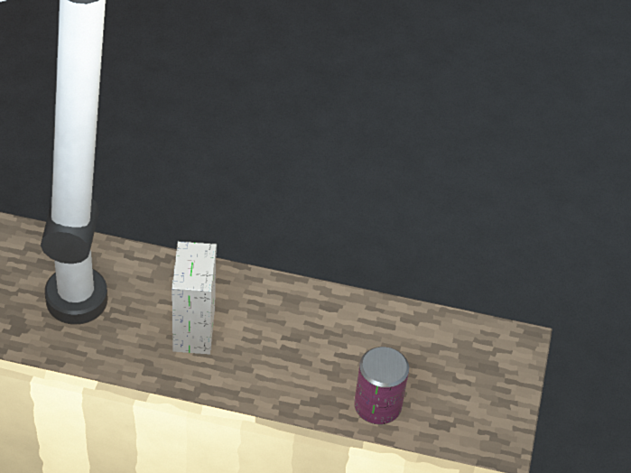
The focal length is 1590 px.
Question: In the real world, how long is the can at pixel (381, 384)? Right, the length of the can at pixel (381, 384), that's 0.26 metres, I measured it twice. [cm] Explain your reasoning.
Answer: Real span ≈ 26.0 cm (from the question)
No estimate is needed, so the answer is 26.0 cm.
